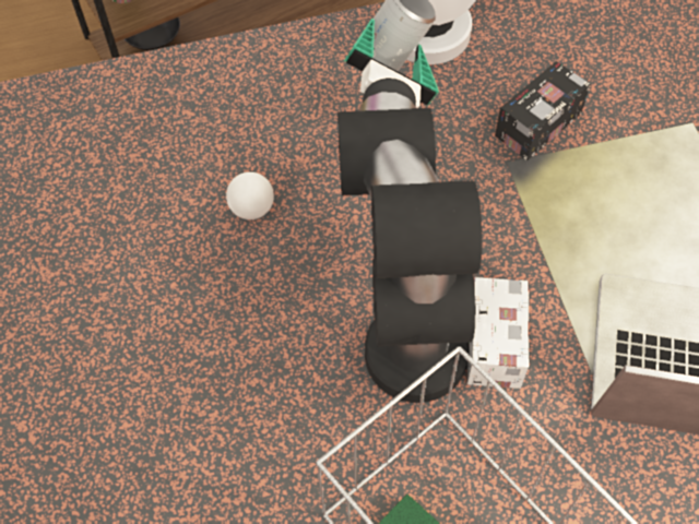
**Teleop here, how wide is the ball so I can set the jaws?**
I'd put it at 0.07 m.

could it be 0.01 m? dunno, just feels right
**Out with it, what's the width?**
It measures about 0.07 m.

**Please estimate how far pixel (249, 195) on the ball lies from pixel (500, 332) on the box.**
Somewhere around 0.4 m.

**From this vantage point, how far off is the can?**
1.36 m or so.

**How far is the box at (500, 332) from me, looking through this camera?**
I'd say 1.24 m.

